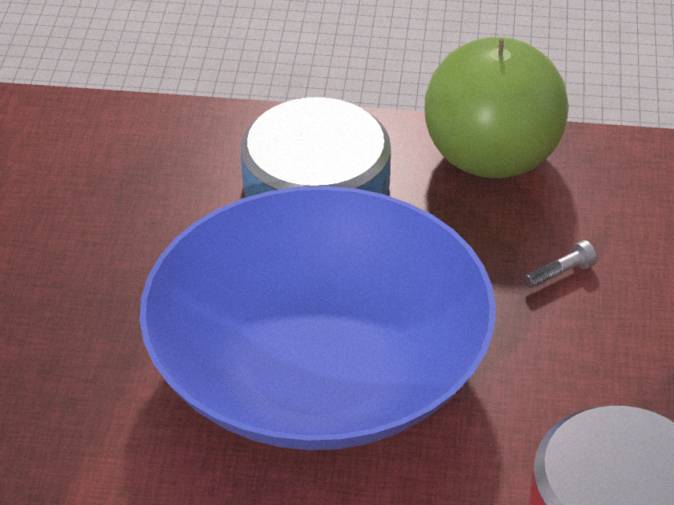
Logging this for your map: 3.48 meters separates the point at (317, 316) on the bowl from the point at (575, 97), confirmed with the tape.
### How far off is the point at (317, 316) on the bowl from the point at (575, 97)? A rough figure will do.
3.48 meters

